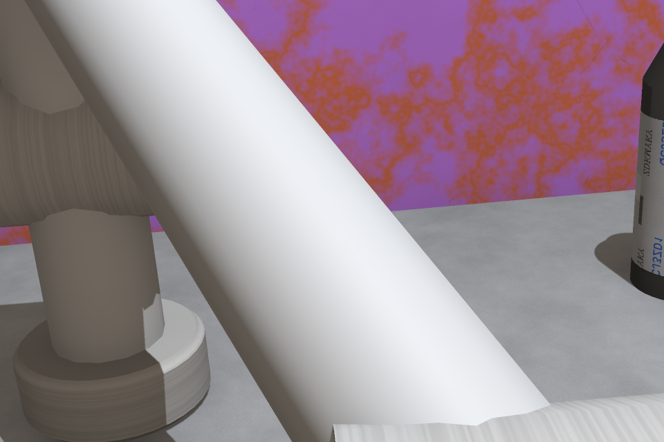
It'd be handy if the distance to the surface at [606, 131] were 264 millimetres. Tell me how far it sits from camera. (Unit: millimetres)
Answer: about 683 millimetres
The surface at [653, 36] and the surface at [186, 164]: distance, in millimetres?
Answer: about 506 millimetres
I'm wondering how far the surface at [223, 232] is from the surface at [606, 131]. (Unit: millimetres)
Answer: about 510 millimetres
